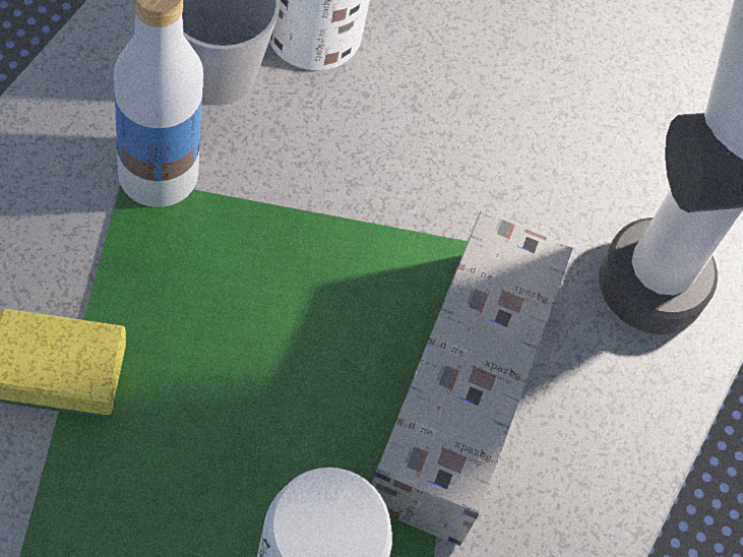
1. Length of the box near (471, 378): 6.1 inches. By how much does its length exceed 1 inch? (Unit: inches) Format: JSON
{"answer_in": 5.1}
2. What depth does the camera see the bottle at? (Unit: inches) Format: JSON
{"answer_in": 28.4}
